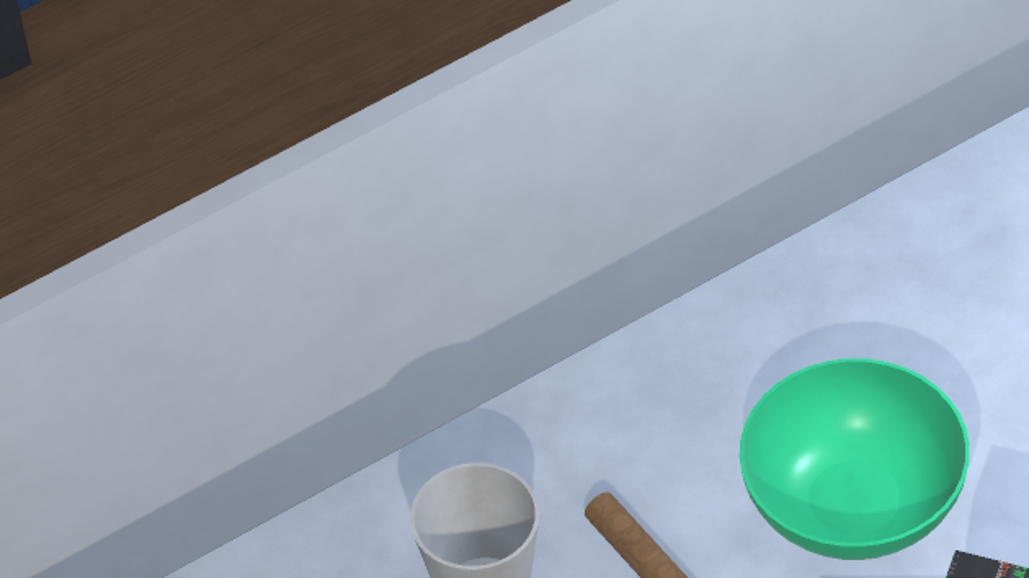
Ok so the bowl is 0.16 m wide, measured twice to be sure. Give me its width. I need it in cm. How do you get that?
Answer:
Actual span = 16.0 cm (from the question)
Answer: 16.0 cm
